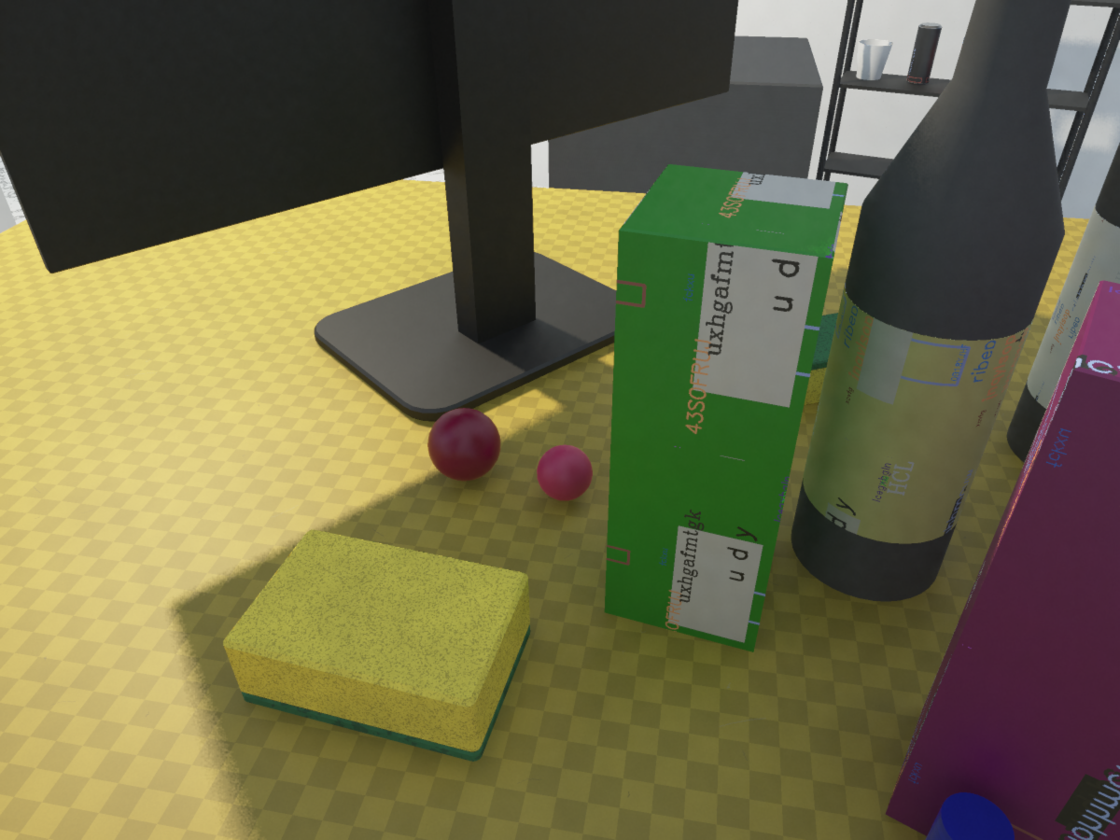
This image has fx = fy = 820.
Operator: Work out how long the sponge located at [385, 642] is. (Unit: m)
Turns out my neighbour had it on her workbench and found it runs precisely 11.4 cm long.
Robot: It's 0.114 m long.
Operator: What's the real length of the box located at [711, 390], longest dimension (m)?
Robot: It's 0.202 m long.
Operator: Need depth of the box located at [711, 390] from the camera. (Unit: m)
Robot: Depth: 0.299 m.
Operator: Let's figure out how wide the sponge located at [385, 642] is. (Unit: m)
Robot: 0.077 m wide.
